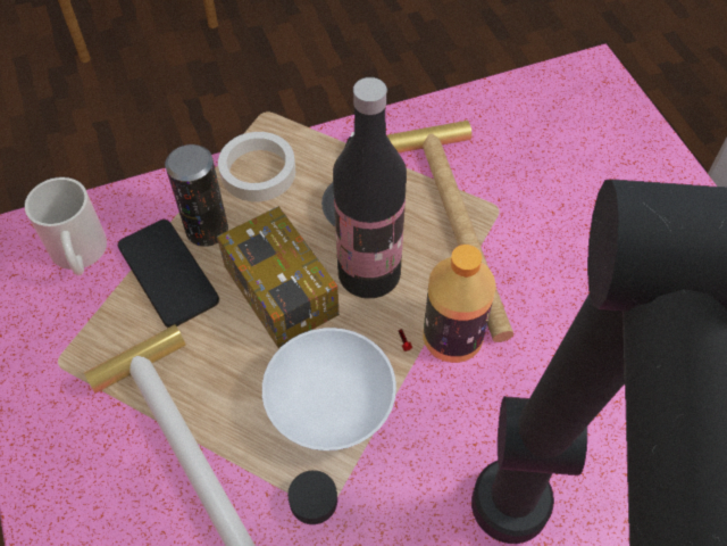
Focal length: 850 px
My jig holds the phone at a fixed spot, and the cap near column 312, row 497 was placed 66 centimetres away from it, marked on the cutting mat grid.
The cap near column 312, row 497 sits 66 centimetres from the camera.
